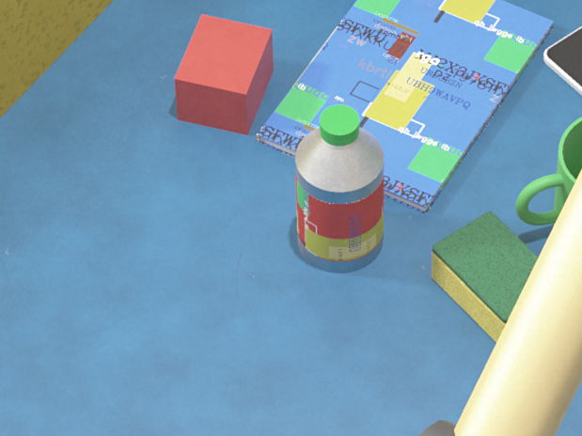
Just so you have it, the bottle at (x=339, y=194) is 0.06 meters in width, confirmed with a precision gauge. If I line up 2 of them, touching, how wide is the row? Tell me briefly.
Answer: It works out to 0.12 meters.
